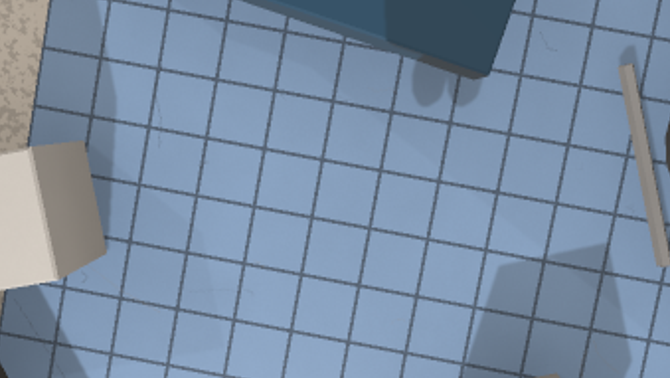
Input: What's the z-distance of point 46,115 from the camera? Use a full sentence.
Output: The camera depth at point 46,115 is 9 inches.
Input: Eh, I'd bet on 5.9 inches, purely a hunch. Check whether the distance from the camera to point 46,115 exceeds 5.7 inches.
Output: yes
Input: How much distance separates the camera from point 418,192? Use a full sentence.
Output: In camera coordinates, point 418,192 has a depth of 8.8 inches.
